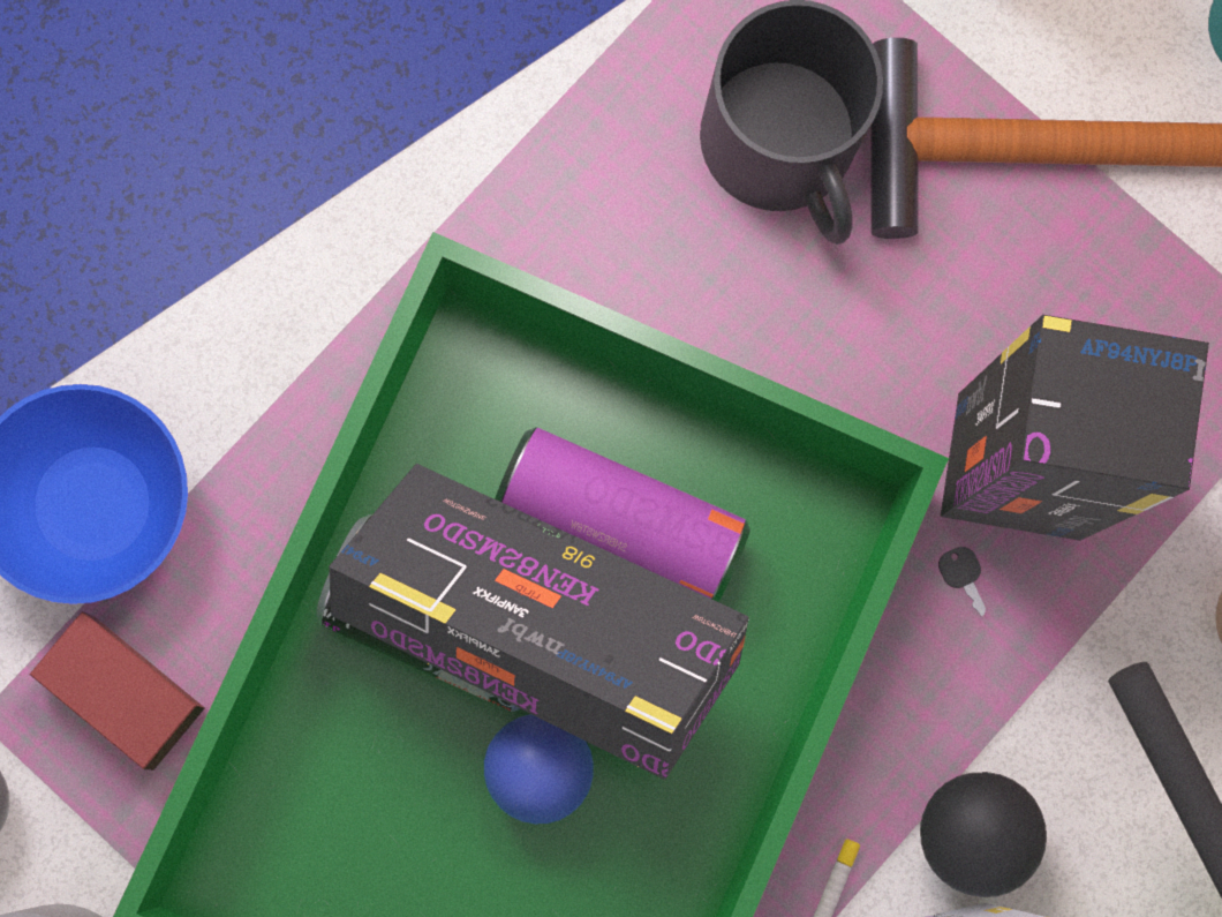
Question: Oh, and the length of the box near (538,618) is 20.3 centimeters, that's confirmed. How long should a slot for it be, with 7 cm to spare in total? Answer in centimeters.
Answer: 27.3

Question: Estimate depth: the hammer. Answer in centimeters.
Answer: 119.3

